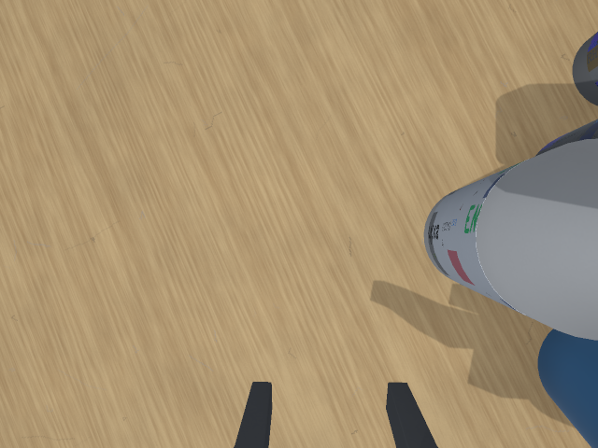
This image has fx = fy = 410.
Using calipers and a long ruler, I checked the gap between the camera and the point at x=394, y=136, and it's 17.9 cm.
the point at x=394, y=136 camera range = 17.9 cm.
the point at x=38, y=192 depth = 20.2 cm.
